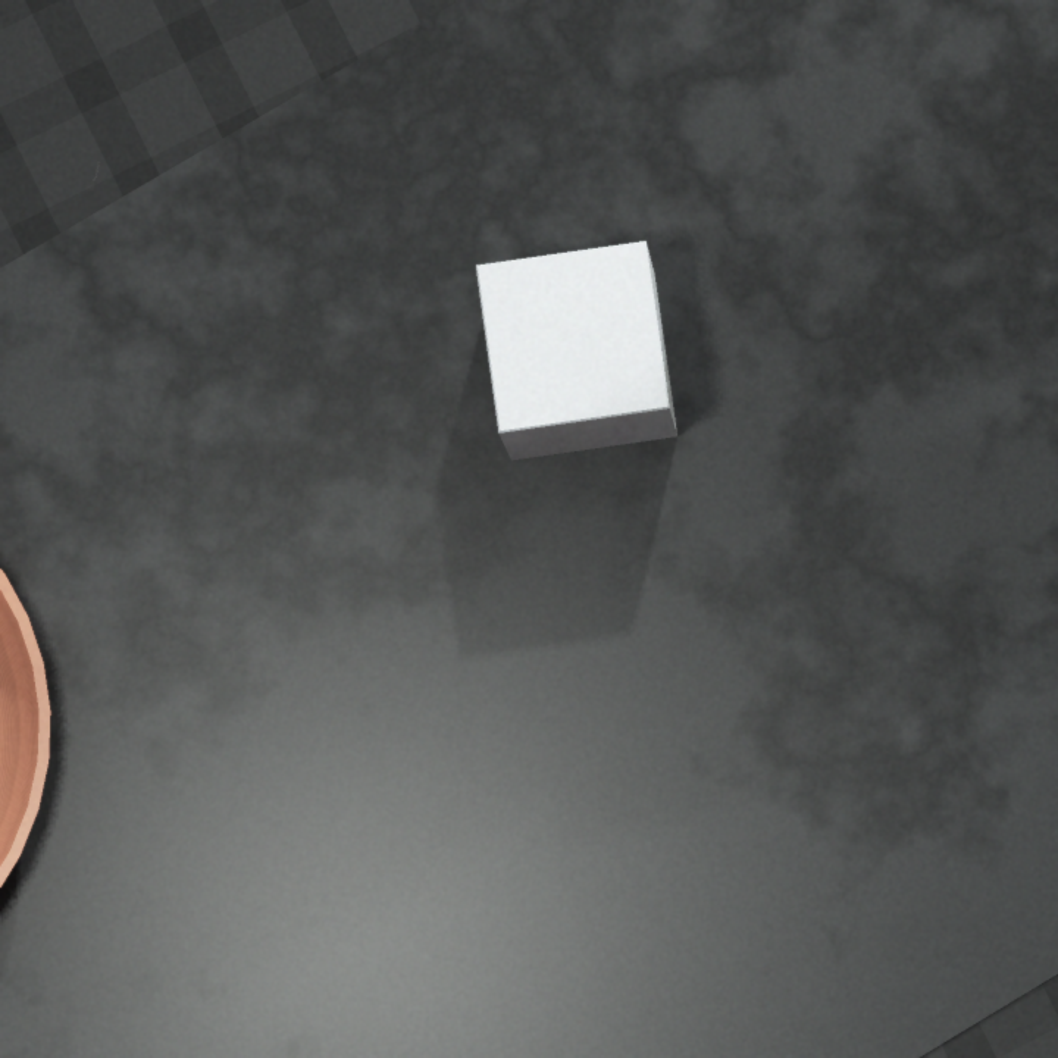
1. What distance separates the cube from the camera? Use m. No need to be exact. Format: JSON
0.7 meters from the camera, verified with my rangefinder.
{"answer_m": 0.7}
